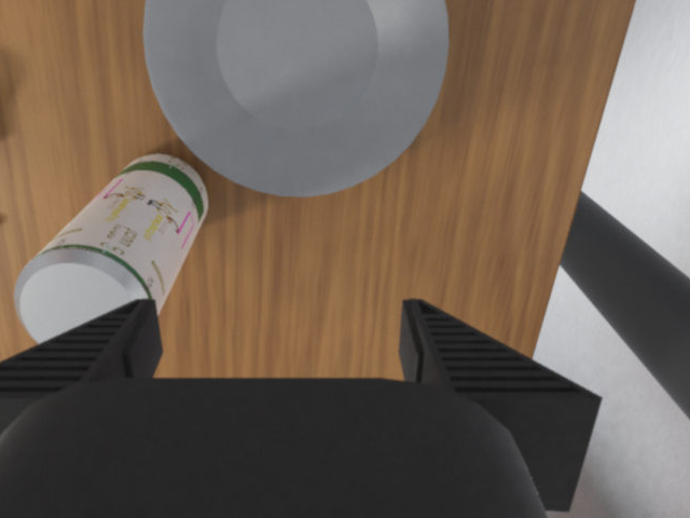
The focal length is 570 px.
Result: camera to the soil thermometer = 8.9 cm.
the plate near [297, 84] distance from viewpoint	30.3 cm
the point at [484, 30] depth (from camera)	30 cm
